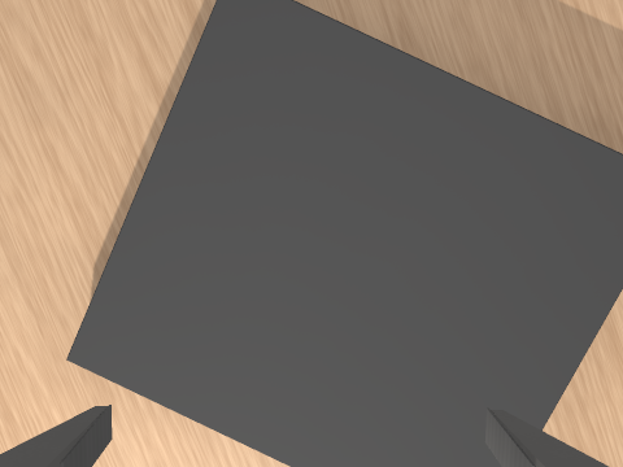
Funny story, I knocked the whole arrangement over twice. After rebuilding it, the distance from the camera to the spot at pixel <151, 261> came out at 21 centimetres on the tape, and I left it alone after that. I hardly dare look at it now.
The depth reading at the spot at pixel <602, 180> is 19.7 centimetres.
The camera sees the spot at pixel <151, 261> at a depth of 21 centimetres.
